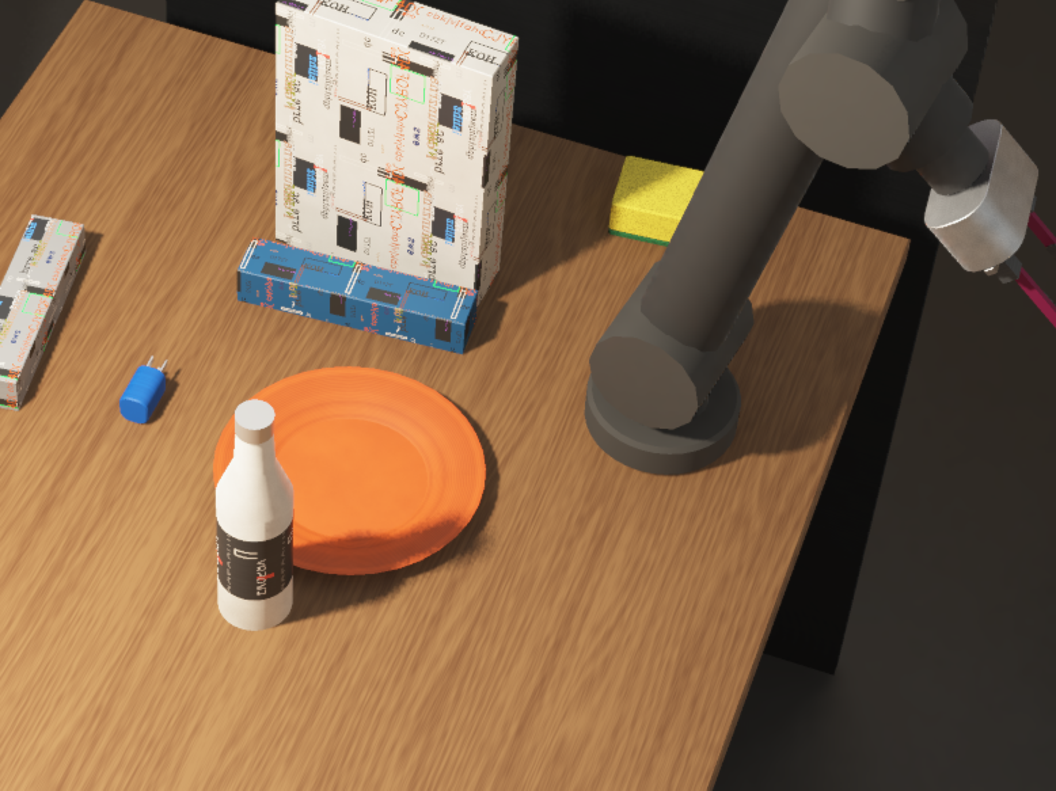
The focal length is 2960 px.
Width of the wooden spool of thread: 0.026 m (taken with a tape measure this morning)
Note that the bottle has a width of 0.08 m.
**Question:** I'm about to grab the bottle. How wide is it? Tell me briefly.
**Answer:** 0.08 m wide.

